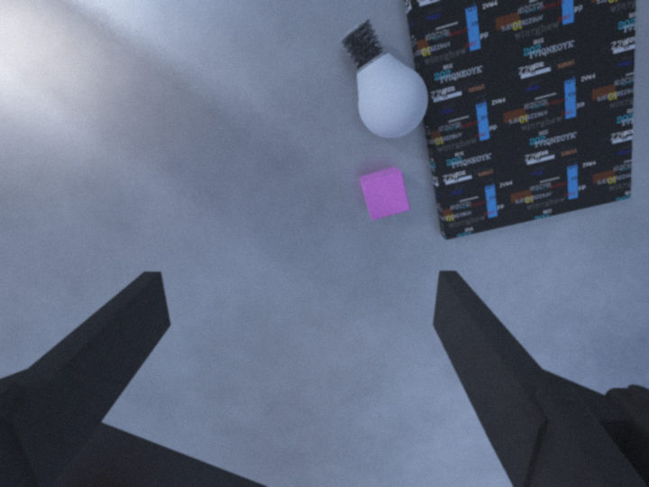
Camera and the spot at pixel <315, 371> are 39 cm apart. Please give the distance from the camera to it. That's 39 cm.
